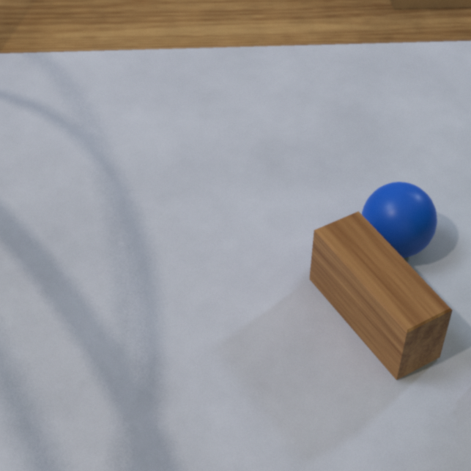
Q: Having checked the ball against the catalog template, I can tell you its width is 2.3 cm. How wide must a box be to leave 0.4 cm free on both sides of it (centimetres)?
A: 3.1
